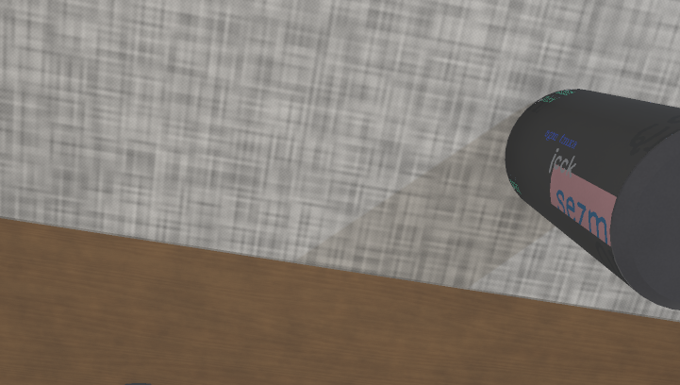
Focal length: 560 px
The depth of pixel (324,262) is 31 cm.
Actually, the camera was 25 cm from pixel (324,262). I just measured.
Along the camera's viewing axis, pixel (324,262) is 25 cm out.
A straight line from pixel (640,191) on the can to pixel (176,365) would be 77.4 cm long.
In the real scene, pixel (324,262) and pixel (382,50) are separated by 9.4 cm, point to point.
